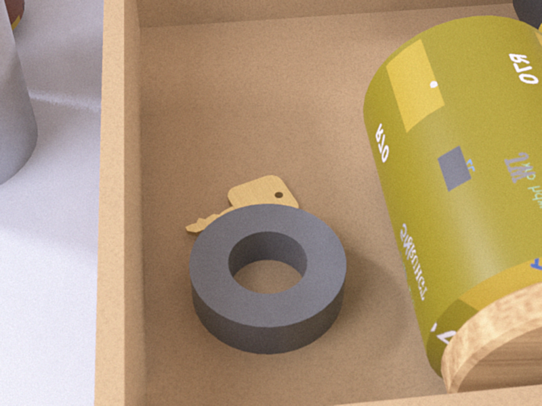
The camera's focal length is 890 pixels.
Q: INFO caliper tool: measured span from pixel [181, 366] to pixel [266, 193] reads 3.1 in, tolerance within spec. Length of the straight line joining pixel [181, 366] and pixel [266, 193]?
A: 3.1 in.
